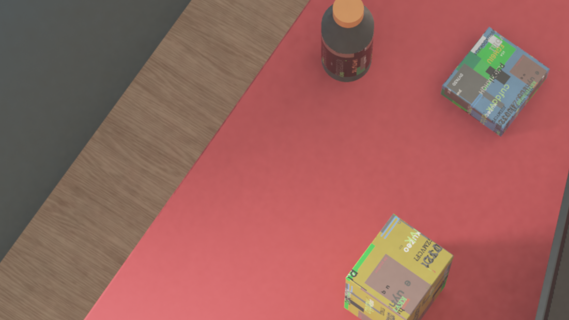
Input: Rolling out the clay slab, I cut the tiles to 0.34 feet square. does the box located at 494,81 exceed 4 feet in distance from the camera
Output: yes
